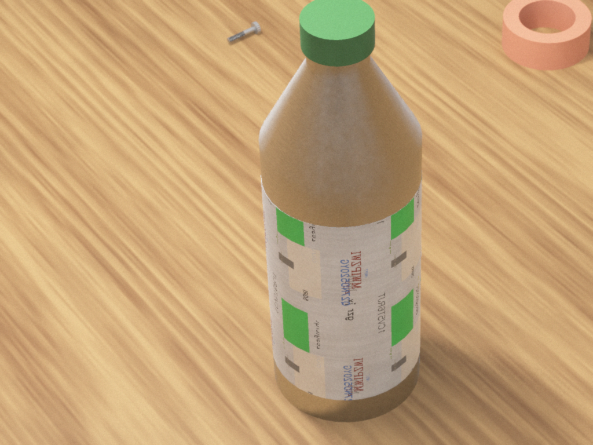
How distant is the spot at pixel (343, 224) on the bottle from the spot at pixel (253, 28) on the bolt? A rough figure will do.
33 centimetres
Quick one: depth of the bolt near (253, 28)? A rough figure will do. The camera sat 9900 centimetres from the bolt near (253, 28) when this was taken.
Roughly 104 centimetres. The 9900 centimetres figure must have the wrong number or unit.
